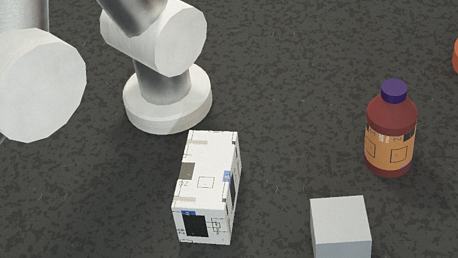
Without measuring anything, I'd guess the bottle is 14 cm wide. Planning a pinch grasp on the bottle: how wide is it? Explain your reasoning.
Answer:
Distance from the camera ≈ 84.0 cm
Endpoints: (366, 126), (415, 129)
Apparent size = √((415 − 366)² + (129 − 126)²) = 49 px
Focal length ≈ 690 px
Physical size = distance from the camera × apparent size / focal length = 84.0 × 49 / 690 = 6.0 cm
